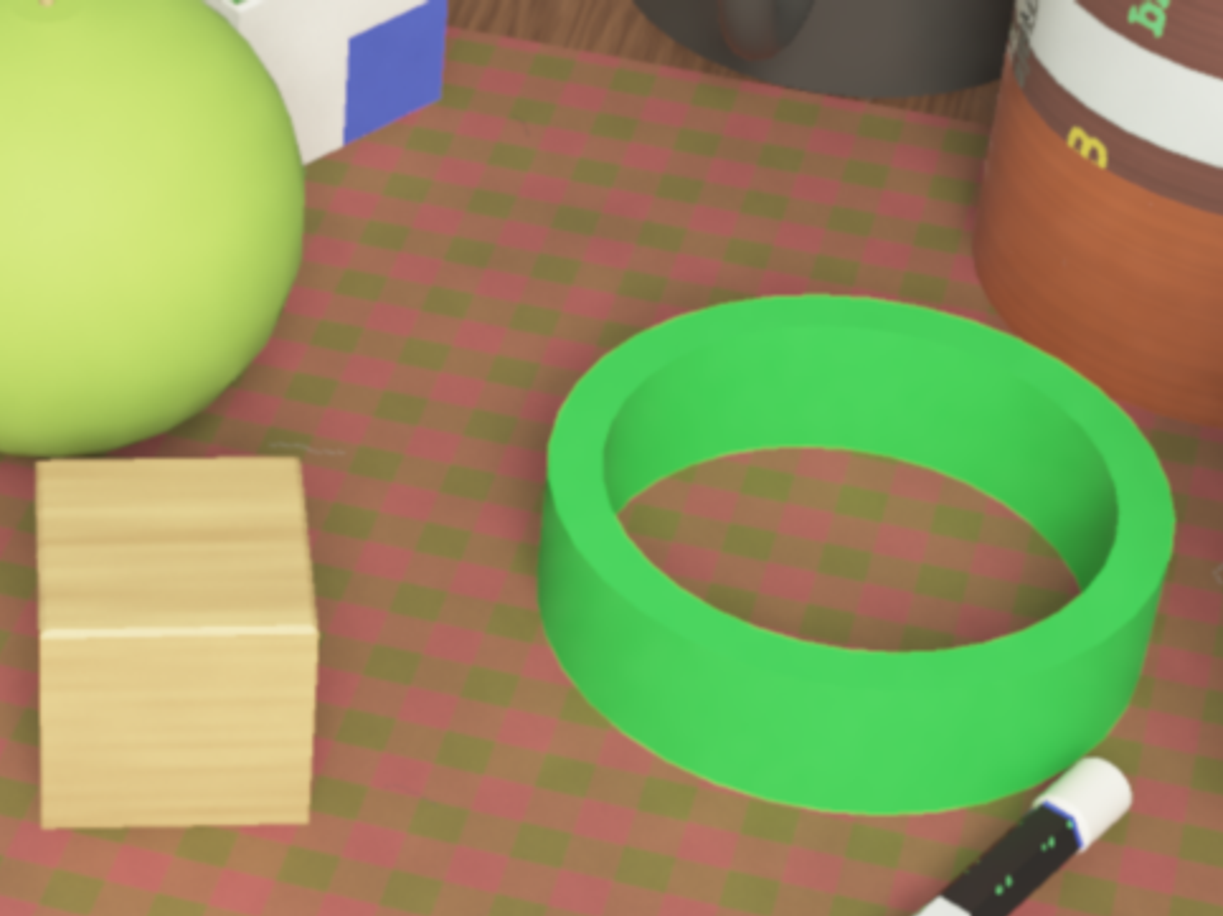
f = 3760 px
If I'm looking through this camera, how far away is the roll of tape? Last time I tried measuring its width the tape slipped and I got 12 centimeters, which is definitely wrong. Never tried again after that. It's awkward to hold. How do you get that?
True span ≈ 8.8 cm
Edge pixels: (545, 493), (1152, 615)
Apparent span = √((1152 − 545)² + (615 − 493)²) = 619 px
Distance = focal length × true span / apparent span = 3760 × 8.8 / 619 = 53.5 cm
